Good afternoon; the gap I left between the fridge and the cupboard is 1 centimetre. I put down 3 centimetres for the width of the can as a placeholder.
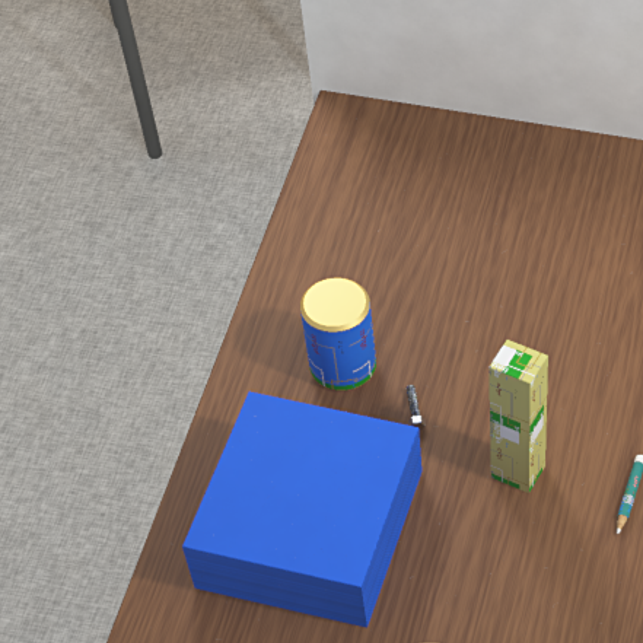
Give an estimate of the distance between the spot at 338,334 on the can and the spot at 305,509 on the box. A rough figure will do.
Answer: 21 centimetres
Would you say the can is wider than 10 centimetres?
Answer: nope
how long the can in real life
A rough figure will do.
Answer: 12 centimetres
